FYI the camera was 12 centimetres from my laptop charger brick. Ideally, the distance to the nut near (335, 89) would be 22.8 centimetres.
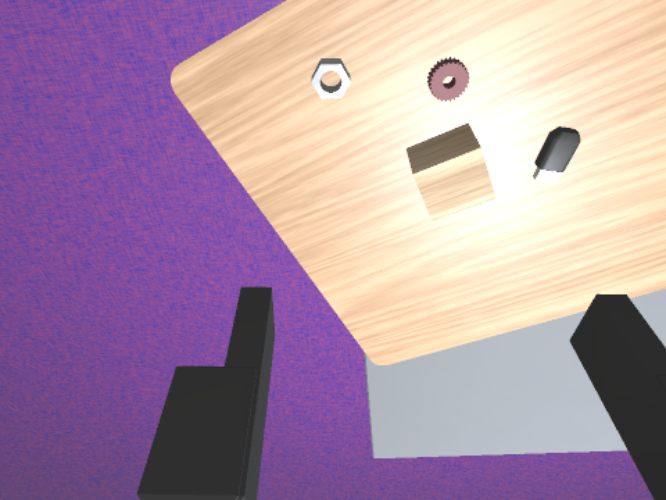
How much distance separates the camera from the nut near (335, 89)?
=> Approximately 34.2 centimetres
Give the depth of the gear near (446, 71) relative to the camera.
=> Approximately 33.2 centimetres
